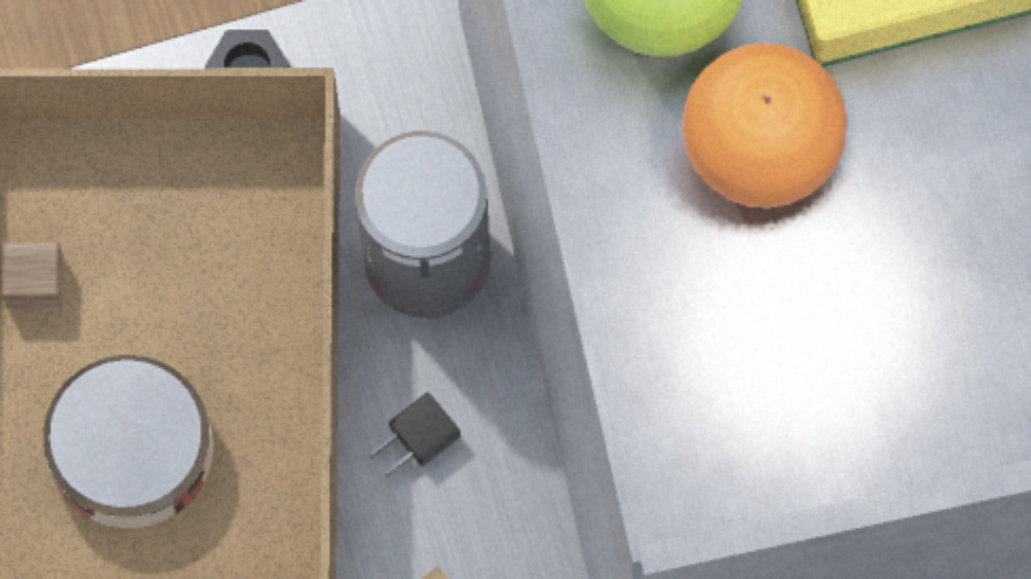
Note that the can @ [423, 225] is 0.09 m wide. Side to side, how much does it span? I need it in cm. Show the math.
Actual span ≈ 9.0 cm (given)
There's nothing to calculate: the width is 9.0 cm.
